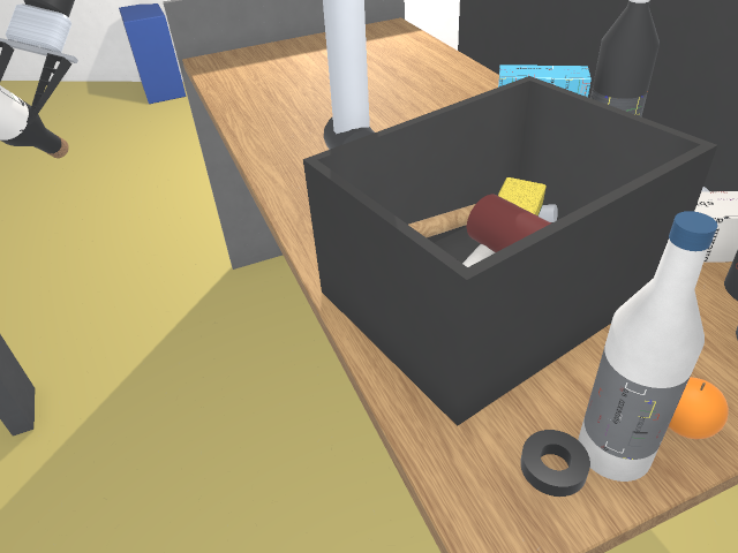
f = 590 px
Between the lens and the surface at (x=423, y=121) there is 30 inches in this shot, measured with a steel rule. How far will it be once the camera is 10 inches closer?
20 inches.
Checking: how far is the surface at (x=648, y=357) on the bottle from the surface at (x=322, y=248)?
16.3 inches.
